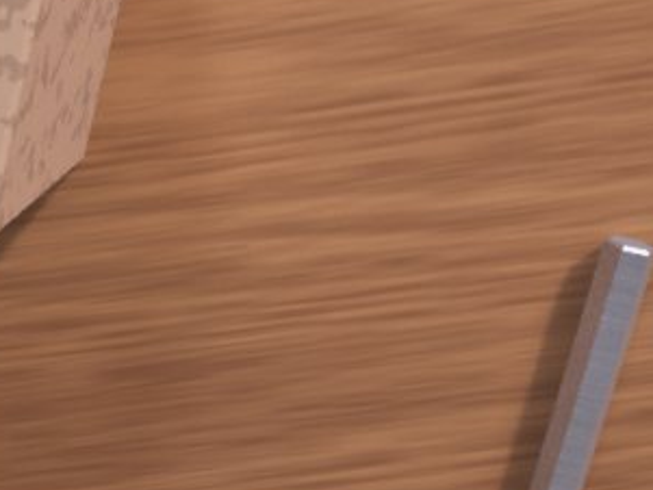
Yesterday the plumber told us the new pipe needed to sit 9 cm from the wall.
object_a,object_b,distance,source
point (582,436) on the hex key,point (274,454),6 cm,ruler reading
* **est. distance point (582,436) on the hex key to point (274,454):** 6 cm
